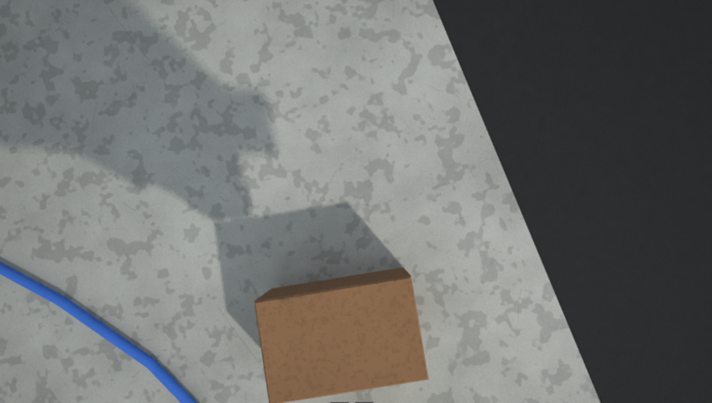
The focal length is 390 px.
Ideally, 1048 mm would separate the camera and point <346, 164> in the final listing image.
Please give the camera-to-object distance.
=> About 201 mm.
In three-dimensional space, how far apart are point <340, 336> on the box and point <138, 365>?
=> Roughly 112 mm in a straight line.
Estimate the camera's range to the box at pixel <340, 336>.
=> 164 mm, roughly.
